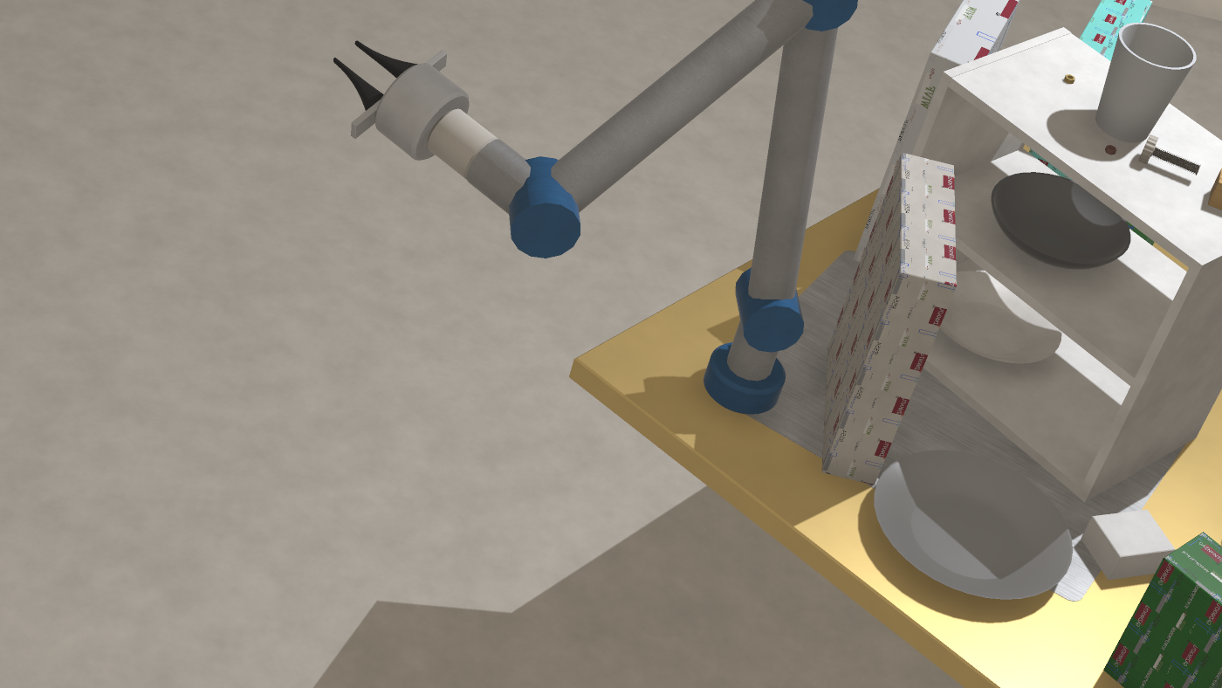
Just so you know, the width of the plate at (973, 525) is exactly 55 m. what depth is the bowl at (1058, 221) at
2.53 m
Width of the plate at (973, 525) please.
55 m can't be right. It looks like about 0.2 m.
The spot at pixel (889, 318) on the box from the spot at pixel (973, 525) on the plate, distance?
0.26 m
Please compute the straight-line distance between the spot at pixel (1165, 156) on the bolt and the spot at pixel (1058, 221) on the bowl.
0.2 m
